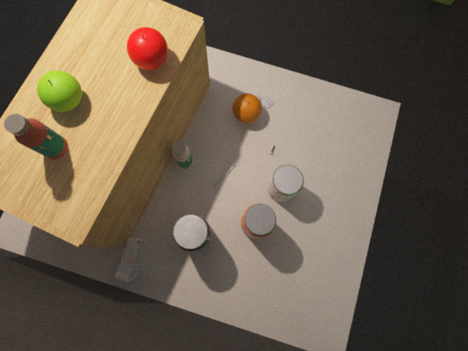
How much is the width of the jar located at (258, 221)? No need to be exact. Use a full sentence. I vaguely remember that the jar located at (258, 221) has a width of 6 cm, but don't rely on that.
For the jar located at (258, 221), the width is 7 cm.
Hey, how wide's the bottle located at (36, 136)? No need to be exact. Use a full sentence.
The bottle located at (36, 136) measures 4 cm across.
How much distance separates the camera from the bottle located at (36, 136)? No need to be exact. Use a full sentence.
The range from the camera to the bottle located at (36, 136) is 52 cm.
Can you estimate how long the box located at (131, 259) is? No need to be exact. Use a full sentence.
The longest visible dimension of the box located at (131, 259) is 10 cm.
